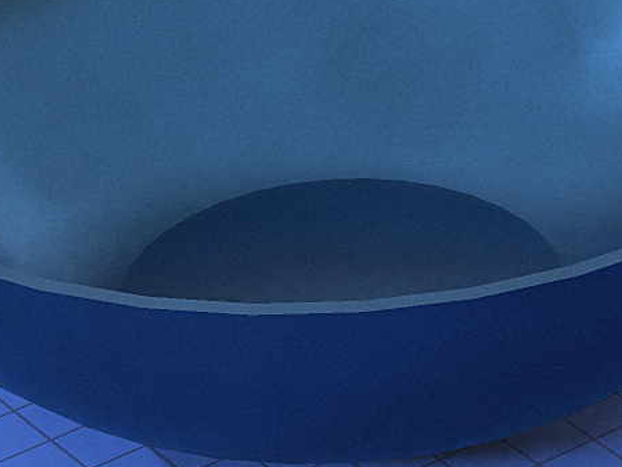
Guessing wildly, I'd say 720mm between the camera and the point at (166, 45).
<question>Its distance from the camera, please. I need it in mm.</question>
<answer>Around 808mm</answer>
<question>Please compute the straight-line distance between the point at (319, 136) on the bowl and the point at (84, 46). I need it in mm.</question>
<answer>Around 44mm</answer>
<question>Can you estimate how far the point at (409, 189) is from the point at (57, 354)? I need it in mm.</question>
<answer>Around 129mm</answer>
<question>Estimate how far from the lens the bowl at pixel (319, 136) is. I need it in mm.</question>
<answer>Around 804mm</answer>
